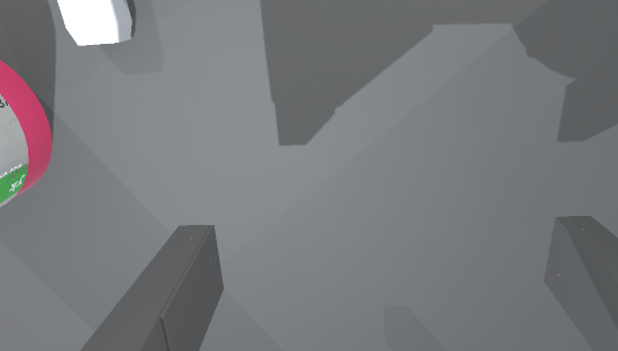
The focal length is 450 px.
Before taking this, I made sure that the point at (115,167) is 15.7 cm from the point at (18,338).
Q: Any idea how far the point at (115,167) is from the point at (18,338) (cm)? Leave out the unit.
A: 15.7
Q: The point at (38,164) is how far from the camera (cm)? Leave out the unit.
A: 25
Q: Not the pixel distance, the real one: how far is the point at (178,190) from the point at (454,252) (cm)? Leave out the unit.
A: 16.5
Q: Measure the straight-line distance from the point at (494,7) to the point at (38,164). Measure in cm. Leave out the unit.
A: 24.5
